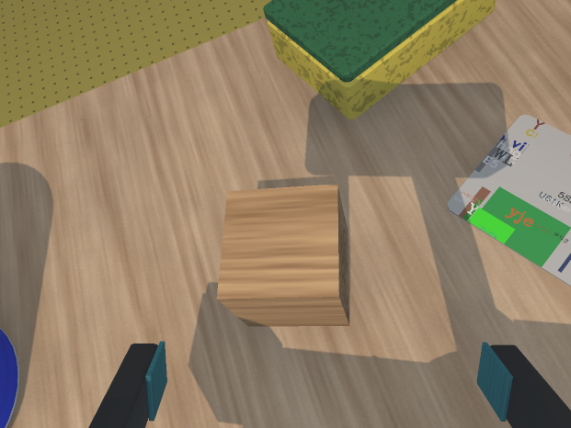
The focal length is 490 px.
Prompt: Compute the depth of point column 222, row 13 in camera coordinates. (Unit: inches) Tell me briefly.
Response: 49.7 in from the camera.

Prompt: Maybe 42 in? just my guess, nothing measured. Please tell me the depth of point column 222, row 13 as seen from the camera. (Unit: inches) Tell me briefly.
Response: Approximately 49.7 in.

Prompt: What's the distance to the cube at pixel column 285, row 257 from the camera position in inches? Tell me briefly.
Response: About 6.1 in from the camera.

